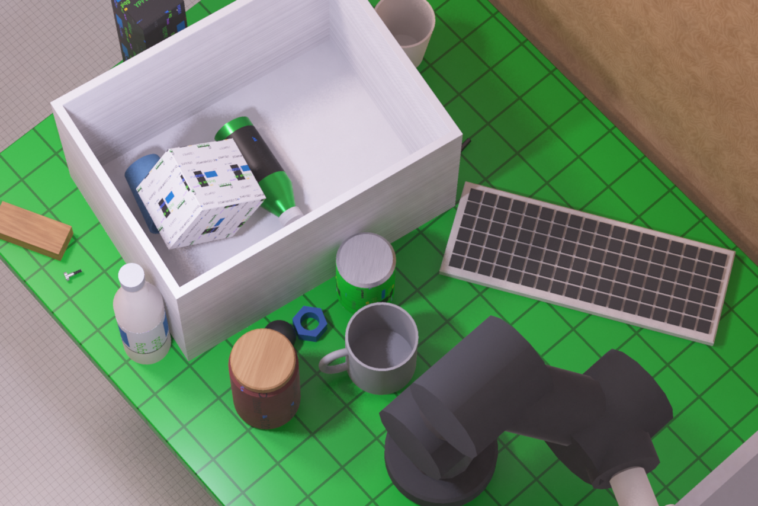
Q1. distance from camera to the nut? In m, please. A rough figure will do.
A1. ~2.9 metres

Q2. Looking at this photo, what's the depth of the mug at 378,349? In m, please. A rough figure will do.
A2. ~2.9 metres

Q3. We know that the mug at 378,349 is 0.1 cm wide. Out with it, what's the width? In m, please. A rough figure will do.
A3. I think there's been a mix-up: it looks like 0.1 metres, not 0.1 cm.

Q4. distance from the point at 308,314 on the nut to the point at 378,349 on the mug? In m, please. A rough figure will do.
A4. ~0.1 metres

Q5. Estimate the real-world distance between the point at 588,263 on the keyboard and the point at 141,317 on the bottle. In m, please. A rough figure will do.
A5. ~0.6 metres

